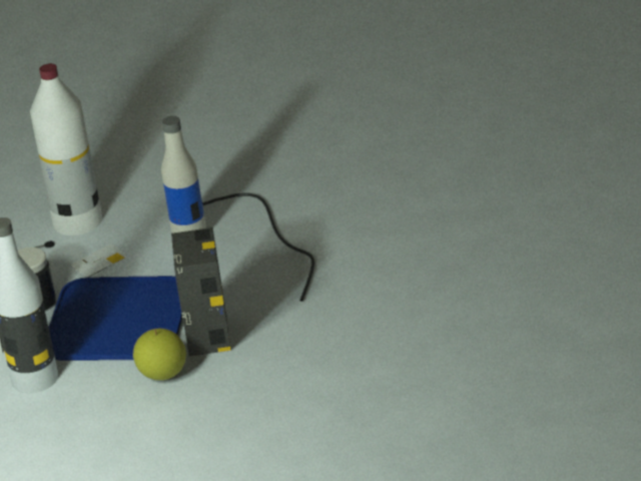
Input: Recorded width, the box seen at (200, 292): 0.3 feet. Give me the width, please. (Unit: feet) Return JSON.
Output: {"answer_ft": 0.3}
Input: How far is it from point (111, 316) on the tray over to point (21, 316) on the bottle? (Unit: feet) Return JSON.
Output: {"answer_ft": 1.1}
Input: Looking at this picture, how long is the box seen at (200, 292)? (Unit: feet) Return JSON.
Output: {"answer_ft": 0.9}
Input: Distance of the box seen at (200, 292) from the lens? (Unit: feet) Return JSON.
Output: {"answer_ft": 16.2}
